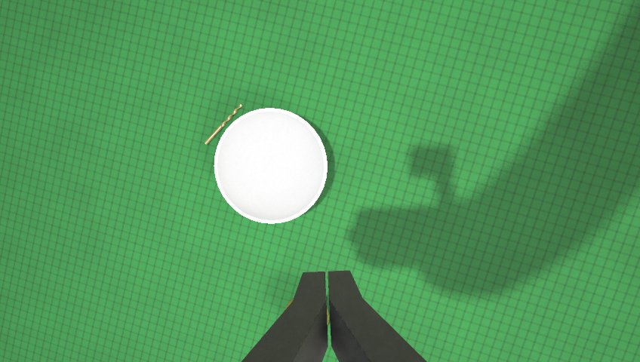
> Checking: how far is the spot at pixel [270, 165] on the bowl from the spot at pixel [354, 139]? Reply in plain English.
From the spot at pixel [270, 165] on the bowl to the spot at pixel [354, 139] it is 8.4 centimetres.
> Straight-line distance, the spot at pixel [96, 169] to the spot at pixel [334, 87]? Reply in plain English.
The distance from the spot at pixel [96, 169] to the spot at pixel [334, 87] is 25.8 centimetres.
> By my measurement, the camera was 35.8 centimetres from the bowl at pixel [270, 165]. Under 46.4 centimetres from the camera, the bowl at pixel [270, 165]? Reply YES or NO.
YES.
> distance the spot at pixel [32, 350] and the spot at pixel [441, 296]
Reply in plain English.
From the spot at pixel [32, 350] to the spot at pixel [441, 296] it is 44.2 centimetres.
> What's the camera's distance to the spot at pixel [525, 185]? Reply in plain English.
The spot at pixel [525, 185] sits 33.7 centimetres from the camera.
